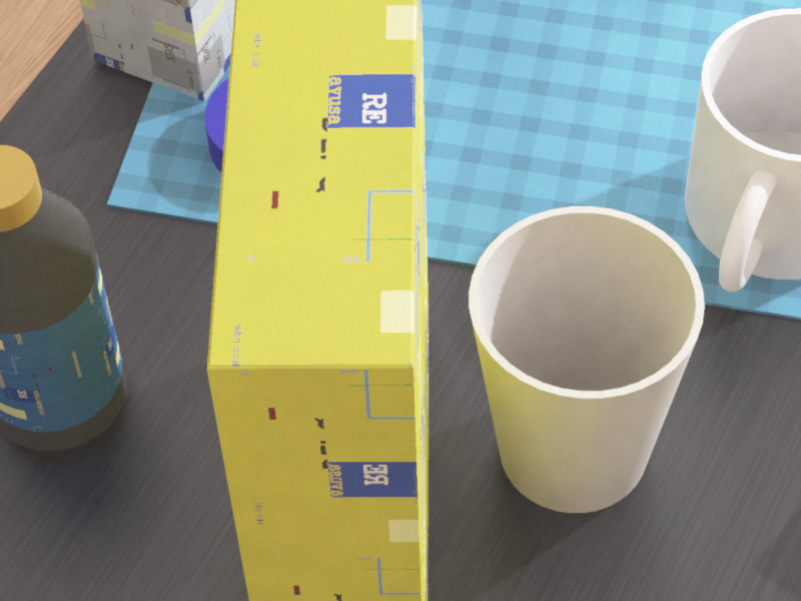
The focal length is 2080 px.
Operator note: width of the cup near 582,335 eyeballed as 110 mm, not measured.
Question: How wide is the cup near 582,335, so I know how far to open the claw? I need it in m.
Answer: It's about 0.081 m across.

